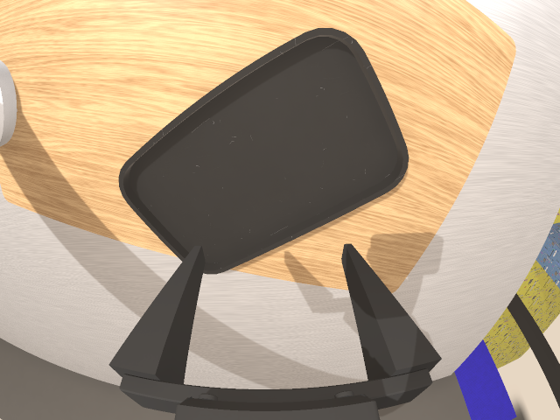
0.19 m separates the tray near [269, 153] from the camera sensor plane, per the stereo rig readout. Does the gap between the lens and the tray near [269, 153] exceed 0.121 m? yes
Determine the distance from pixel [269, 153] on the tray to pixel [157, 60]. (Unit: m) 0.111 m
